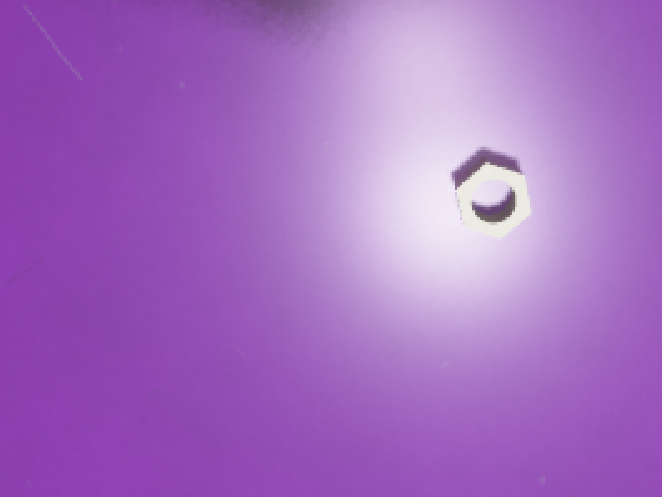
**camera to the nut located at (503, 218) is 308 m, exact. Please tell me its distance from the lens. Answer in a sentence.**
I think there's been a mix-up: it looks like 308 millimetres, not 308 m.

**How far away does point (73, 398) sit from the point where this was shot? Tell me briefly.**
355 millimetres, roughly.

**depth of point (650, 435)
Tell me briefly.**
Approximately 341 millimetres.

